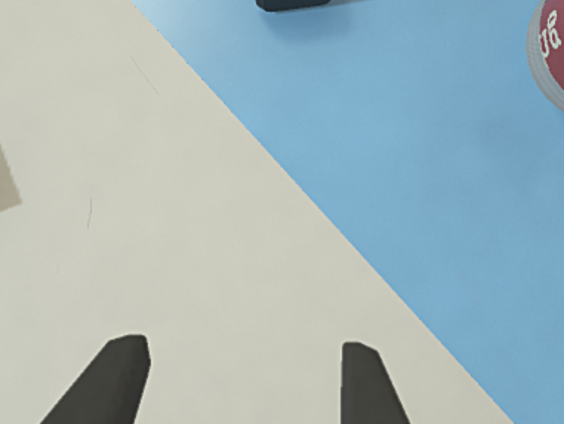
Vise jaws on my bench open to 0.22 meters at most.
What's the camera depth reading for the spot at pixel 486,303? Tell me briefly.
The depth of the spot at pixel 486,303 is 0.257 meters.

